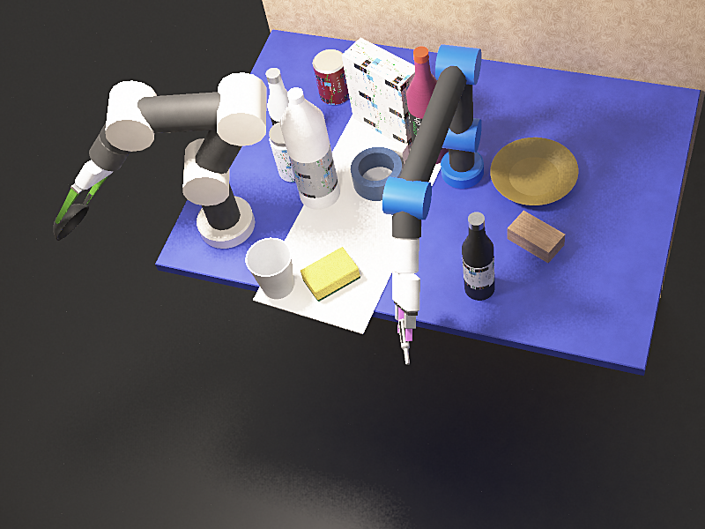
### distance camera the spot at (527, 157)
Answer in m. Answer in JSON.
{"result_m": 2.23}

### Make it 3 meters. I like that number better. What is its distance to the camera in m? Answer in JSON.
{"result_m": 2.23}

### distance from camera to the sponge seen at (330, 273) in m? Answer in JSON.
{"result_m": 2.08}

